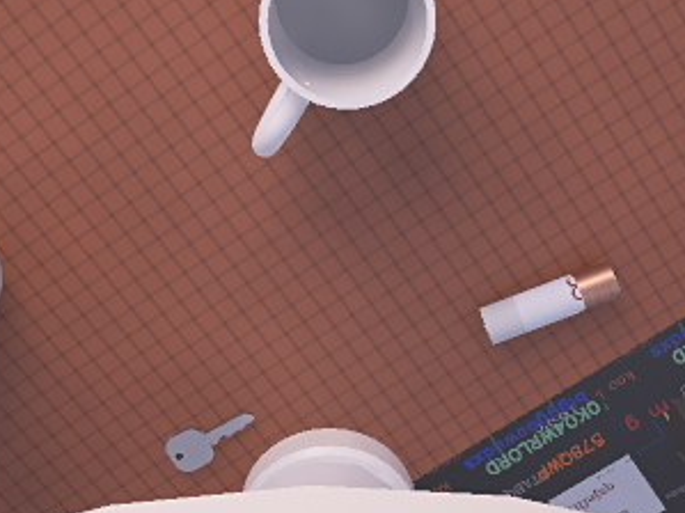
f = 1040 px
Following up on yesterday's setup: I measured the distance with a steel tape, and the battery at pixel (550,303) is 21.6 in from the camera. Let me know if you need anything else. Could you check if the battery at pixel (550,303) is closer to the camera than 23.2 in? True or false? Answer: True.
